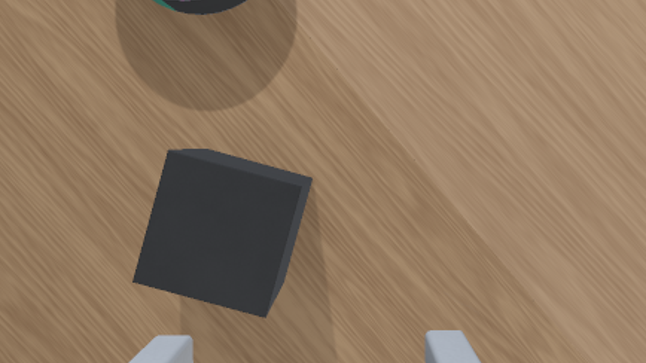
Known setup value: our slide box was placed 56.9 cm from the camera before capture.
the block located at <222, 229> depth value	21.8 cm.
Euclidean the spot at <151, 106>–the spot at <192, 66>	3 cm.
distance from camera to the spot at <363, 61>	26.5 cm.
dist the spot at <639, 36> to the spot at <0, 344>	36.5 cm.
